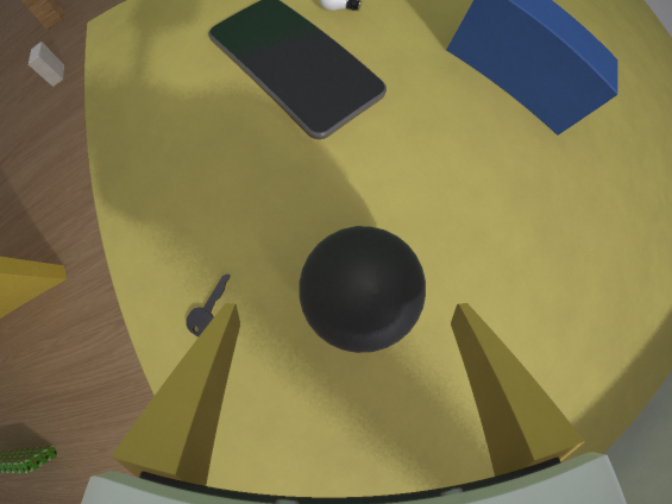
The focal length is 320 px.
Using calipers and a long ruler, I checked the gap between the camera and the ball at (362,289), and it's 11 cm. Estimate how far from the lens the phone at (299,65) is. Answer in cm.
Depth: 17.1 cm.
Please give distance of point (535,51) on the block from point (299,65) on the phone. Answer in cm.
Straight line: 15.2 cm.
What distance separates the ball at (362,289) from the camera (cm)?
11 cm from the camera.
